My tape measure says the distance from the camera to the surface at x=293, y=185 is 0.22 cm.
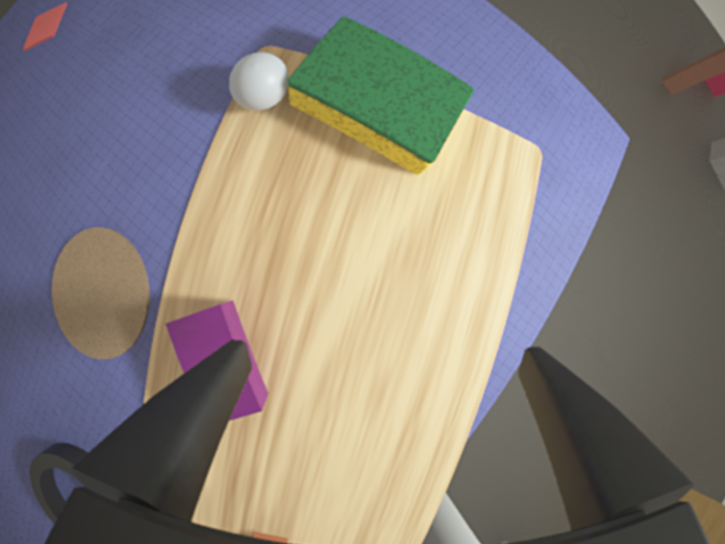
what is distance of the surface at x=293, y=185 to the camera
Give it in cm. About 22.1 cm, going by the photo. Is 0.22 cm a typo?
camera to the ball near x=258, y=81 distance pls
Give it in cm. 18.2 cm
